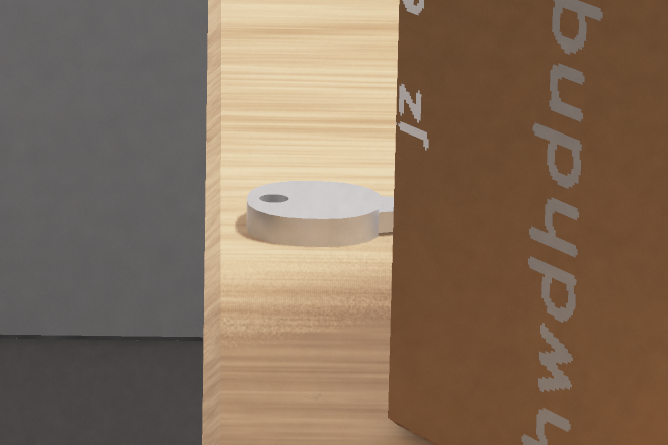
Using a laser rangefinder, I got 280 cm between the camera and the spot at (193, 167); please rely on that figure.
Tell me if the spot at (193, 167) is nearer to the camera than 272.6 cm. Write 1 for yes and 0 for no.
0
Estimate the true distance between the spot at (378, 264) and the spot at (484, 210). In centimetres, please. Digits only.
9
